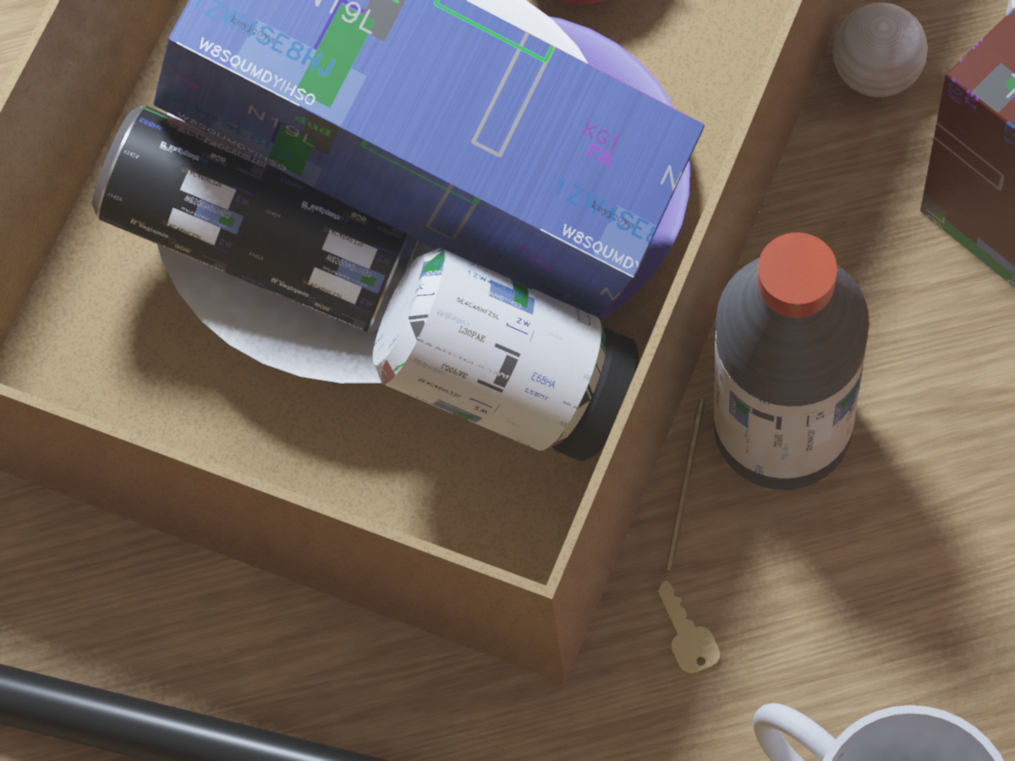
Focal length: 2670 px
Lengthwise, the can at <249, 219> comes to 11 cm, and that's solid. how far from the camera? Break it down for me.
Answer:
Real size: about 11.0 cm (as stated)
Opposite edges: (106, 156), (400, 279)
Apparent size = sqrt((400 - 106)^2 + (279 - 156)^2) = 319 px
Depth = focal length * real size / apparent size = 2670 * 11.0 / 319 = 92.1 cm
